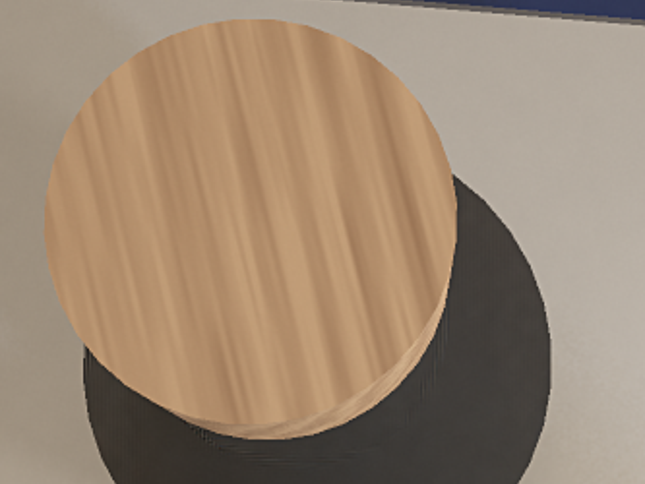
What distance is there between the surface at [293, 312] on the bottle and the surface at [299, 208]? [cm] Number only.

0.8

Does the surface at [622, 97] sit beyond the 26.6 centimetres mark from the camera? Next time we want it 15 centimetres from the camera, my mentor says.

yep

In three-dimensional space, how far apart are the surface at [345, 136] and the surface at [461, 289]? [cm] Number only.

6

